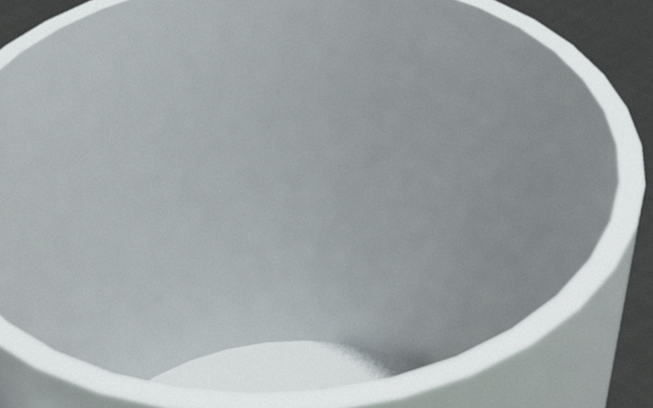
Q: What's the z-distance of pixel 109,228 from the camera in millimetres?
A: Approx. 218 mm
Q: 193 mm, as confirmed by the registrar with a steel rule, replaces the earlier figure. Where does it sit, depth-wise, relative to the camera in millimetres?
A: 193 mm
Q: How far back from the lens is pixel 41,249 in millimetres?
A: Approx. 182 mm
